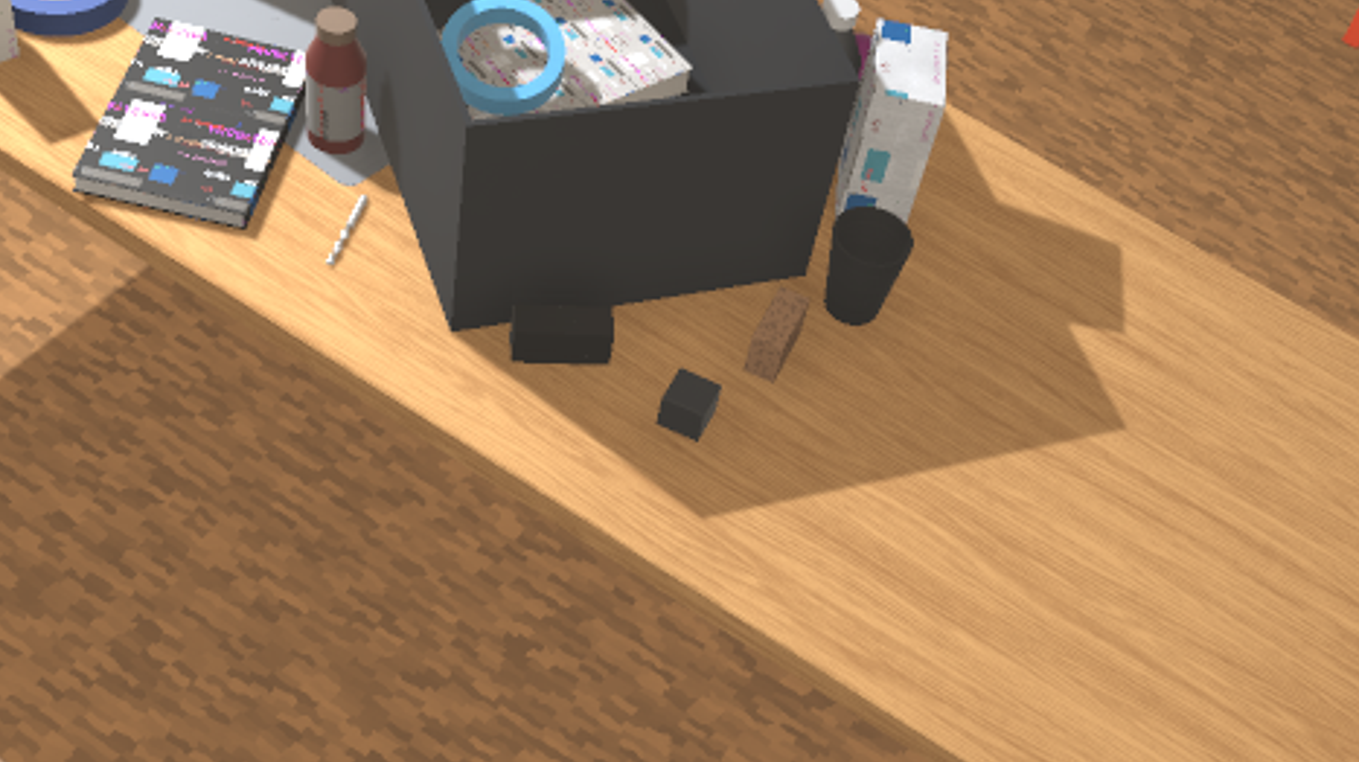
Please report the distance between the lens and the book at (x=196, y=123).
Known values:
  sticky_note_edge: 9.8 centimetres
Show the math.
Real span ~ 13.2 cm
Edges: (112, 103), (279, 143)
Span in the image = sqrt((279 - 112)**2 + (143 - 103)**2) = 172 px
Focal length ~ 1930 px
Distance from the camera = focal length * real span / span in the image = 1930 * 13.2 / 172 = 148.1 cm
